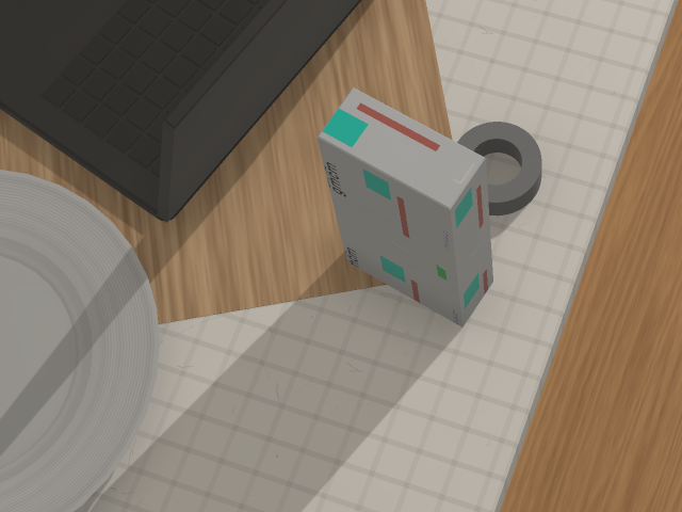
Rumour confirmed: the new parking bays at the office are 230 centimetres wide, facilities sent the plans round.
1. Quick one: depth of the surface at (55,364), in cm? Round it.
It's roughly 111 centimetres from the lens.
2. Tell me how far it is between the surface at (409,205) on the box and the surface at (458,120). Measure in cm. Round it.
Roughly 19 centimetres.
